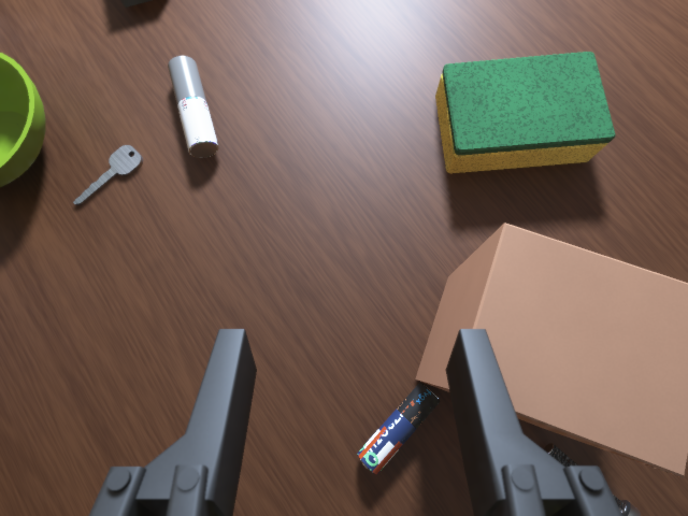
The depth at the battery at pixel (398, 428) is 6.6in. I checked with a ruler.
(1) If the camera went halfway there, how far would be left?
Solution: 3.3in.
